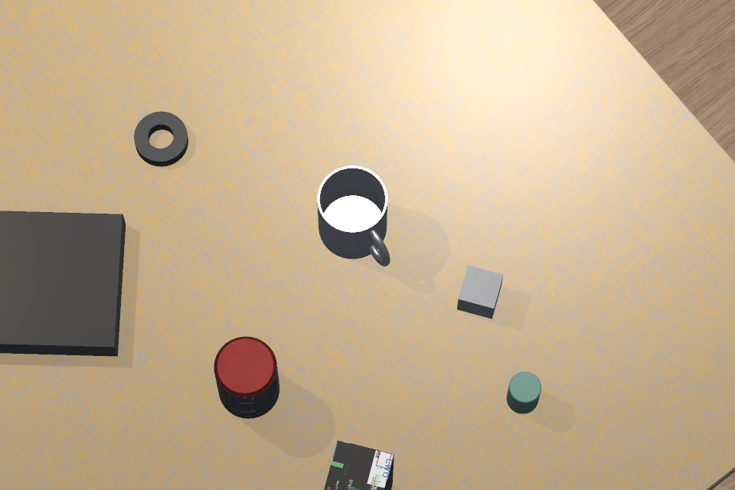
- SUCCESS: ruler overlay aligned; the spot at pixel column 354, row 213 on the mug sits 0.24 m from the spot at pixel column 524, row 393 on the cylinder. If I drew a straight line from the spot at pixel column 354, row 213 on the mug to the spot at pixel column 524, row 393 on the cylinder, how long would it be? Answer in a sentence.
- You said it's 0.24 m.
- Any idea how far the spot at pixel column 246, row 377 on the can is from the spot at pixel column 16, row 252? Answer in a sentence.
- I get 0.26 m.
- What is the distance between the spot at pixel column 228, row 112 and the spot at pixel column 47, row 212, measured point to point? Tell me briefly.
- Straight line: 0.2 m.
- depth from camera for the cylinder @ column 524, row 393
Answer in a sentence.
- The camera is 2.27 m from the cylinder @ column 524, row 393.
